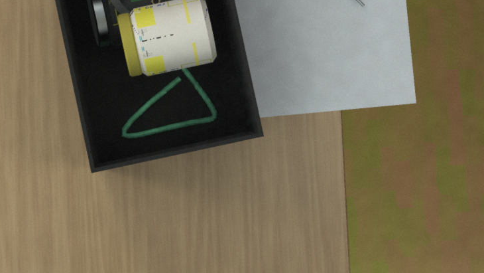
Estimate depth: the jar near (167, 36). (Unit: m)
2.09 m

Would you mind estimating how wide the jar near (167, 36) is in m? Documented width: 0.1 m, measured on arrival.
0.1 m

